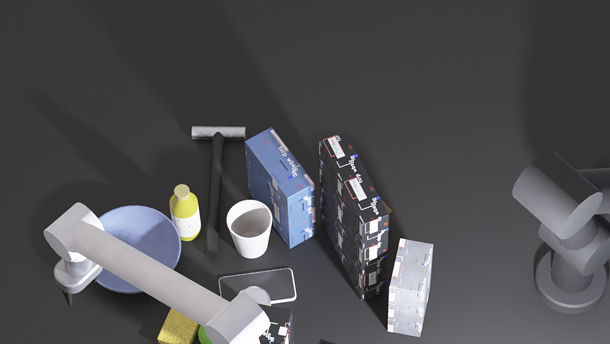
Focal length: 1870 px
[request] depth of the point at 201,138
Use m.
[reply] Somewhere near 3.87 metres.
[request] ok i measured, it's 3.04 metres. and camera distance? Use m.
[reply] 3.04 metres.
